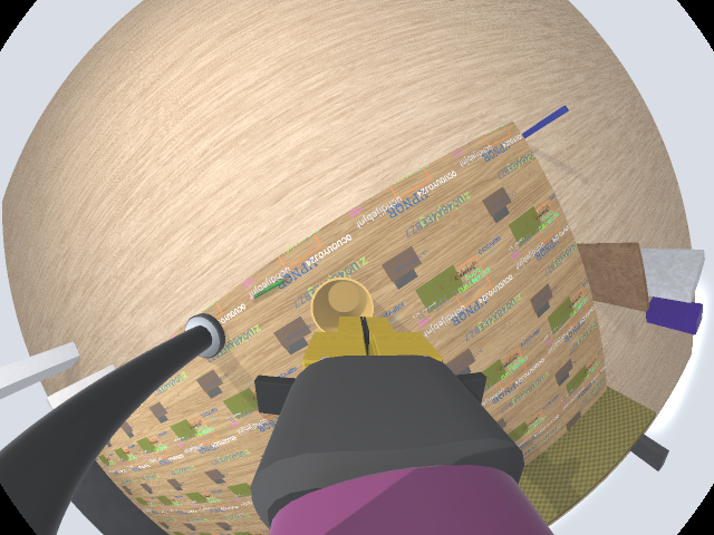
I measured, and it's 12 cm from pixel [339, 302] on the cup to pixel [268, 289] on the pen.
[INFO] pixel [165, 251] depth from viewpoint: 122.2 cm
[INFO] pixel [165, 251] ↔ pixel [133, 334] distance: 66.9 cm
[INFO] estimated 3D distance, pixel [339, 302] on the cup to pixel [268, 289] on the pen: 12 cm
